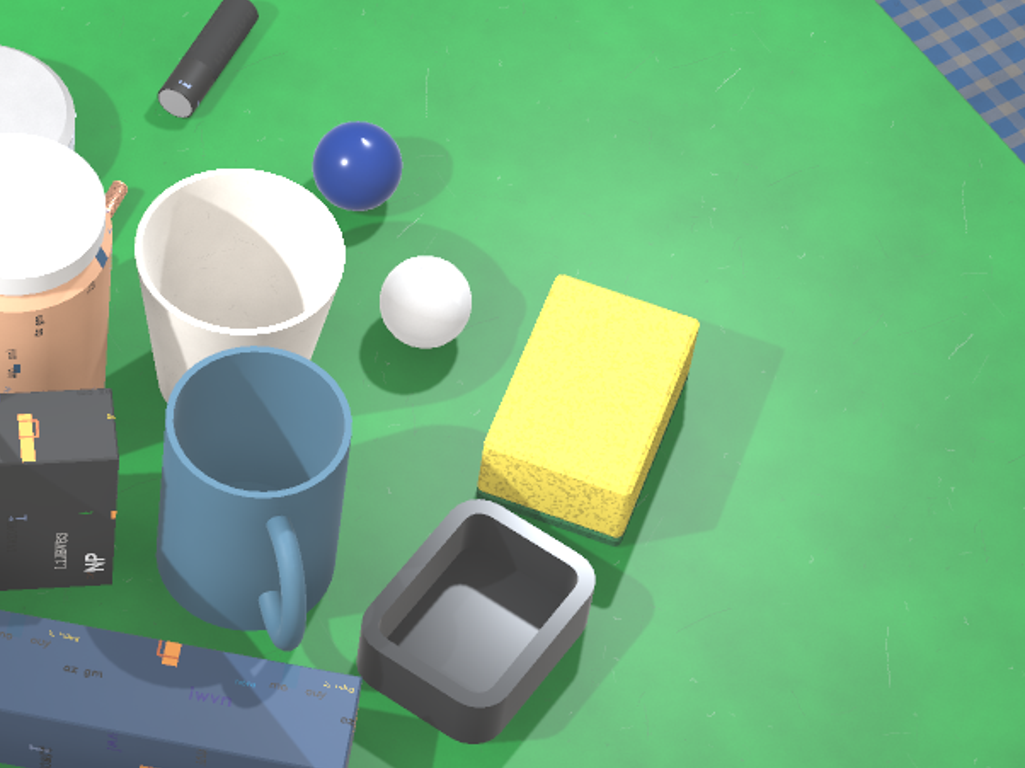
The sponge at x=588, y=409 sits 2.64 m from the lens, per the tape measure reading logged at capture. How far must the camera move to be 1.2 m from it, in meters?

It works out to 1.44 m.

